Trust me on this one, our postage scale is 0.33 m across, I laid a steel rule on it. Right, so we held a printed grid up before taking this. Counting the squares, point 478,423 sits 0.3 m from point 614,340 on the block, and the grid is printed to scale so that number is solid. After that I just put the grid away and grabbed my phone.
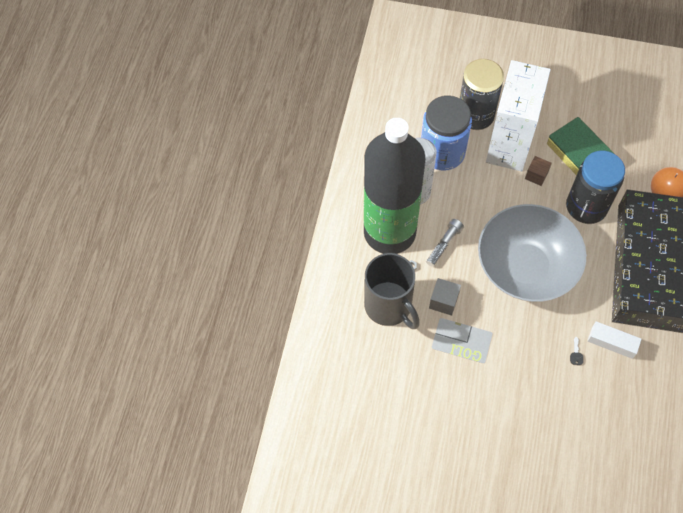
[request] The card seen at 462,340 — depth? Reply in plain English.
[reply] That's 1.8 m.
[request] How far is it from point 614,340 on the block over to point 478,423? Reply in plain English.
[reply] Straight line: 0.3 m.
